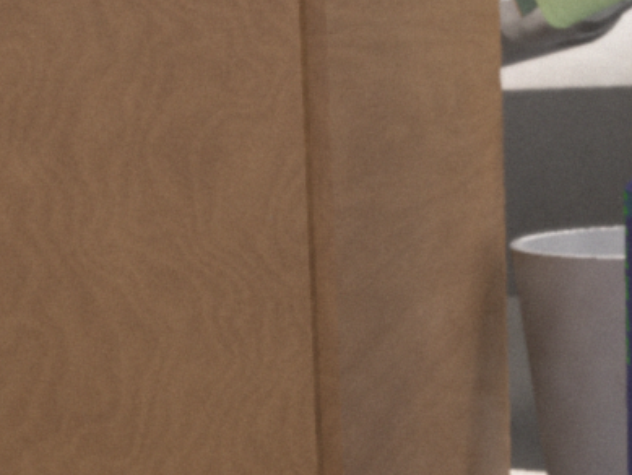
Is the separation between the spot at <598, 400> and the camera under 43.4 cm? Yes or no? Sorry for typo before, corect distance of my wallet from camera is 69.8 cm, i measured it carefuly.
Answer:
No
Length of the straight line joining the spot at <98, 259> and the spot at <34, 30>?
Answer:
Around 4.1 cm, point to point.
